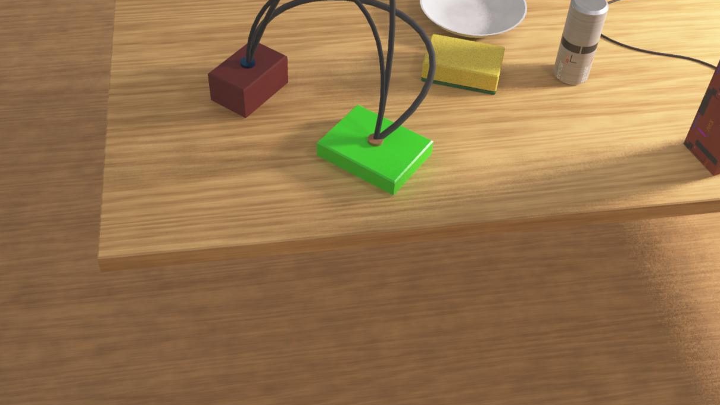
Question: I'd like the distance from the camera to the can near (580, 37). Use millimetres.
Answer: Approximately 1222 millimetres

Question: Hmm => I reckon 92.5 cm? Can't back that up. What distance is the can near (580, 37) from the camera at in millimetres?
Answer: Approximately 1222 millimetres

